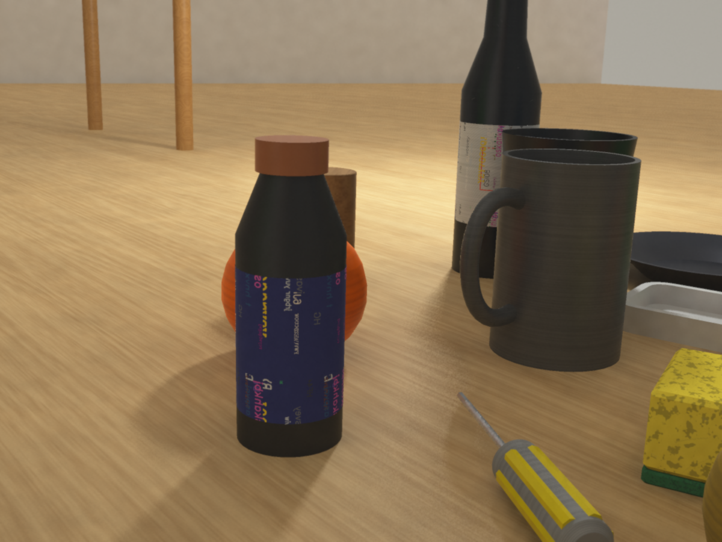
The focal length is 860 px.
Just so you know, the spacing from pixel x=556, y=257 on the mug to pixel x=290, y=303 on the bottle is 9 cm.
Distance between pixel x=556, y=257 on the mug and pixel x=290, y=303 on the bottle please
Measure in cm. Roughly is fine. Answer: It comes to 9 cm.
